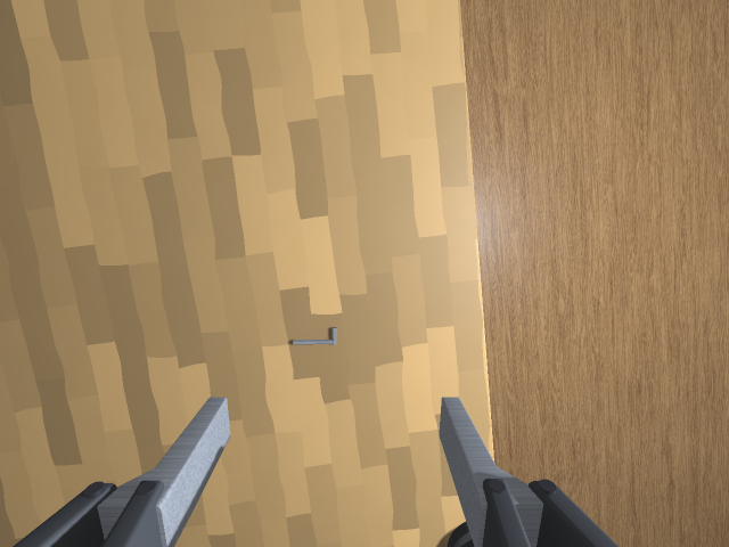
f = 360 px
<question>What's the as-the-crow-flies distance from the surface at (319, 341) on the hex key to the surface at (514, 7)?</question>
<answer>My estimate is 141.8 centimeters.</answer>
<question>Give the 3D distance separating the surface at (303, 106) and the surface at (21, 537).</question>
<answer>~66.9 centimeters</answer>
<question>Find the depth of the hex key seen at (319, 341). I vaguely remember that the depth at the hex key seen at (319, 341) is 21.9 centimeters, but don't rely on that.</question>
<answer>44.8 centimeters from the camera.</answer>
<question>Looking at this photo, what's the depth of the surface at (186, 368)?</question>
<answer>Looks like 45.2 centimeters.</answer>
